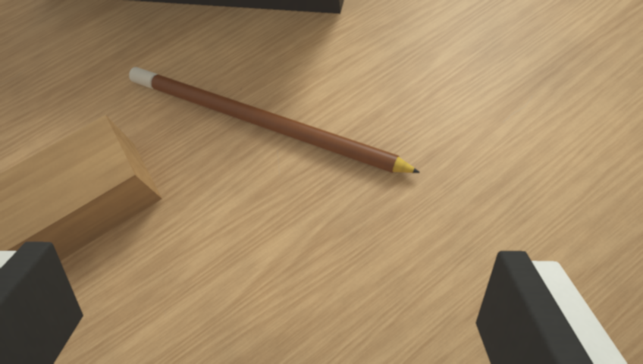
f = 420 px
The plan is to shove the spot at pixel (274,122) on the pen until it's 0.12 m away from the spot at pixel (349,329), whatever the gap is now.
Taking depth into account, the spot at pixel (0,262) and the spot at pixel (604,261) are 0.18 m apart.
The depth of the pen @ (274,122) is 0.18 m.
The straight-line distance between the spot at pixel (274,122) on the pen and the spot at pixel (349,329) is 0.09 m.
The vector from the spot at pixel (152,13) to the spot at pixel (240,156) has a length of 0.11 m.
